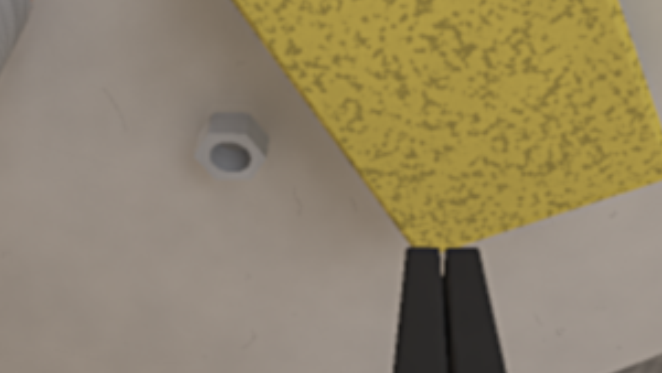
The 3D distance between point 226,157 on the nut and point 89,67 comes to 40 mm.
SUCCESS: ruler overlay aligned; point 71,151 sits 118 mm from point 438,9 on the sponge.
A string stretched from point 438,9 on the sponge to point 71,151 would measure 118 mm.
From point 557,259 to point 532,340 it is 44 mm.
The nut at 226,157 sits 226 mm from the camera.
